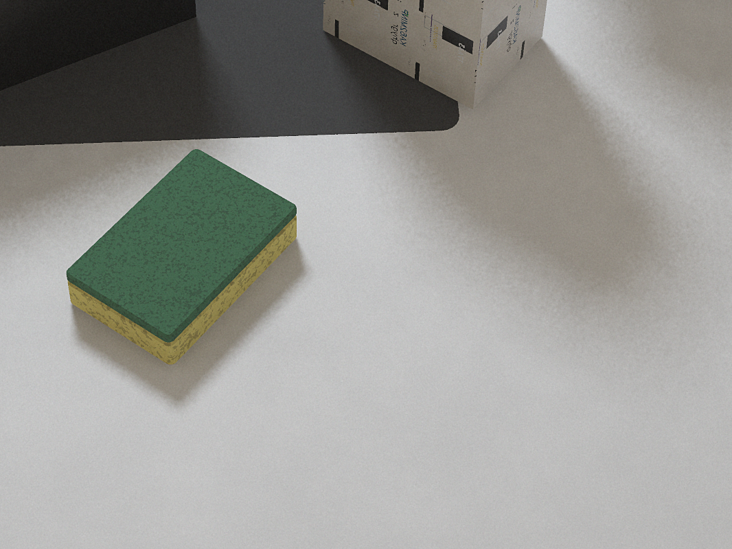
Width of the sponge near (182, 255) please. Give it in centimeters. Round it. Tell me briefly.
Roughly 7 cm.
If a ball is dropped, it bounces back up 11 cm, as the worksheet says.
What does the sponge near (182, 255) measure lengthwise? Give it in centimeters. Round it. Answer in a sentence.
I make the sponge near (182, 255) about 11 cm.
